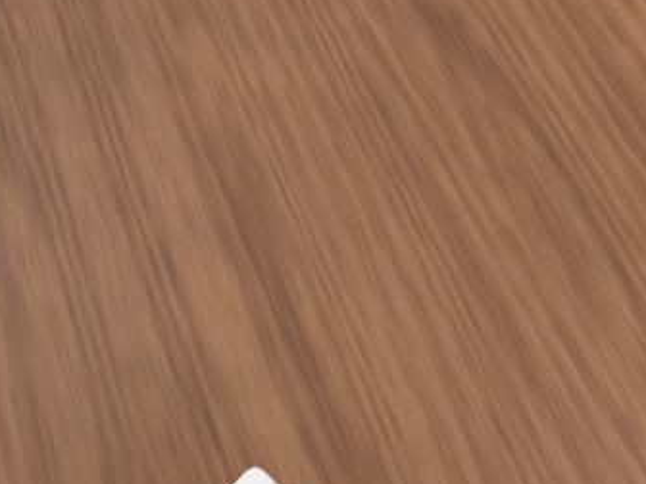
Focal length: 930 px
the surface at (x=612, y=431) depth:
293 mm
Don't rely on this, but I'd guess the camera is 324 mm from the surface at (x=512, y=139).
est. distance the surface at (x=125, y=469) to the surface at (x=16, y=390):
42 mm
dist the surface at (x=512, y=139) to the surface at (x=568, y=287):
62 mm
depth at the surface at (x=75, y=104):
330 mm
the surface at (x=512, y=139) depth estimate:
349 mm
